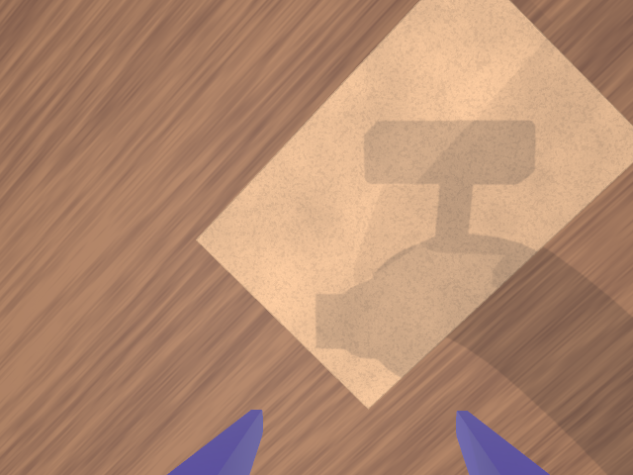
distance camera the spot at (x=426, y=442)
Looks like 27 cm.
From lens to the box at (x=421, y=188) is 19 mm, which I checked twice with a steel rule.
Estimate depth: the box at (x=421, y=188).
19 mm can't be right. It looks like about 19 cm.
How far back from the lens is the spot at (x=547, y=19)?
Somewhere near 23 cm.
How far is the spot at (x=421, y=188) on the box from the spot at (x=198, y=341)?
About 19 cm, straight-line.
